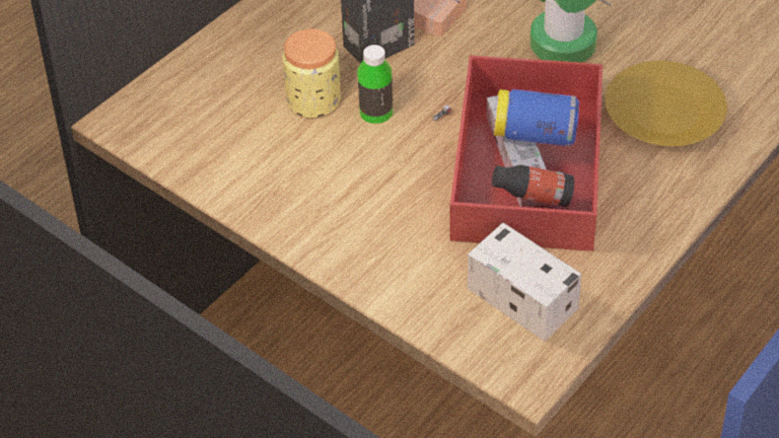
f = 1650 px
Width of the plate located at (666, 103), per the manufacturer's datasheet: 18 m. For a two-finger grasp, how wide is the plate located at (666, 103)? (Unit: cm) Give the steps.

18 m can't be right, so I'll go by the picture.
Distance ≈ 248.9 cm
Endpoints: (607, 91), (726, 115)
Apparent span = sqrt((726 - 607)^2 + (115 - 91)^2) = 121 px
Real span = distance * apparent span / focal length = 248.9 * 121 / 1650 = 18.3 cm
